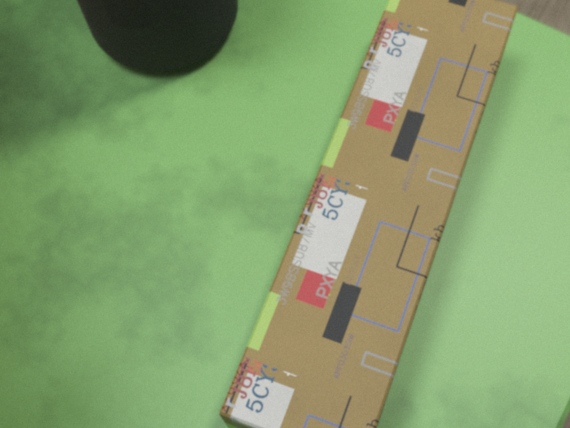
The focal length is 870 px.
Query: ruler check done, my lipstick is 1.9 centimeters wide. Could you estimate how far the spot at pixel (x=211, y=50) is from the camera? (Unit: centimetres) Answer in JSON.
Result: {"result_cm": 34.6}
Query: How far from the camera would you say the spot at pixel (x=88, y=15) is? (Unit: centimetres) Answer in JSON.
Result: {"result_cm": 32.7}
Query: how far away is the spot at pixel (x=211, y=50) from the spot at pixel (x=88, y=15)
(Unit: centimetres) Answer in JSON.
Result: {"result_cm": 4.9}
